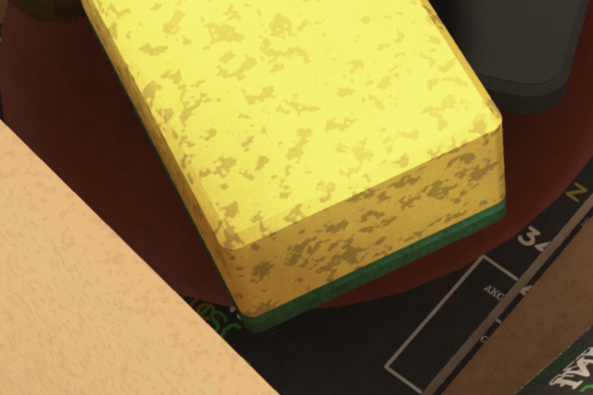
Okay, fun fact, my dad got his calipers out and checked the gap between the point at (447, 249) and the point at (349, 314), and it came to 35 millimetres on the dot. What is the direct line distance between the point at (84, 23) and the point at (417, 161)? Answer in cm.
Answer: 15.8
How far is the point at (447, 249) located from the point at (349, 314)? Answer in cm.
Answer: 3.5
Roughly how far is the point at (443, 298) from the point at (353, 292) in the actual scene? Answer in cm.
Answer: 3.8
